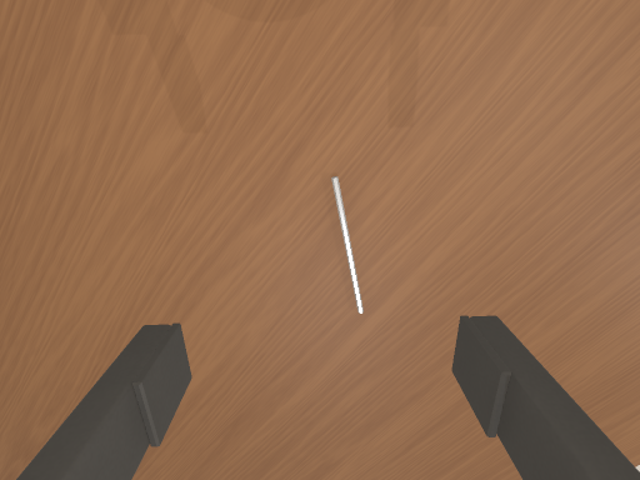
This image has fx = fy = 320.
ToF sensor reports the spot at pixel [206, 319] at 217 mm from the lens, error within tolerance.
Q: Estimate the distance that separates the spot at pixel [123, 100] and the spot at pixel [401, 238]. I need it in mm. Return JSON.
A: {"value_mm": 168}
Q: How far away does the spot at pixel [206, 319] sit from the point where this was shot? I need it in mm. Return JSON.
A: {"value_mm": 217}
